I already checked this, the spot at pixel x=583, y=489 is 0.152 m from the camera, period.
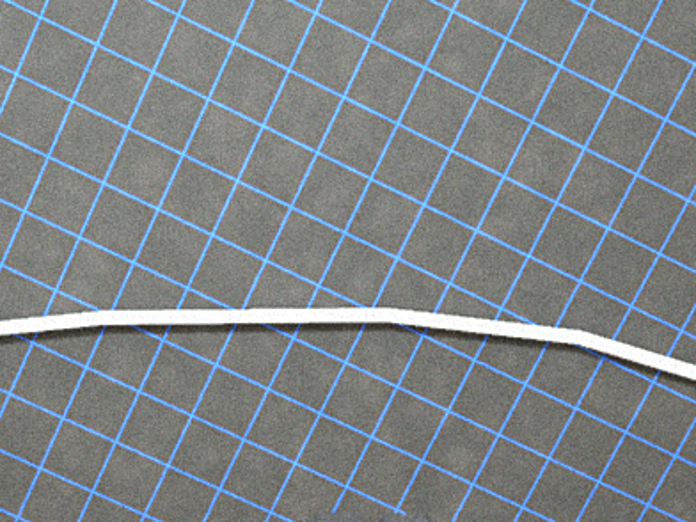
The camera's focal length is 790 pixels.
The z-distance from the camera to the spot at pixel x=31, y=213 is 0.139 m.
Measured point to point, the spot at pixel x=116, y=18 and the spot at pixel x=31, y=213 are 0.038 m apart.
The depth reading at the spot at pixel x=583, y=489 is 0.152 m.
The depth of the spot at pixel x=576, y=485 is 0.152 m.
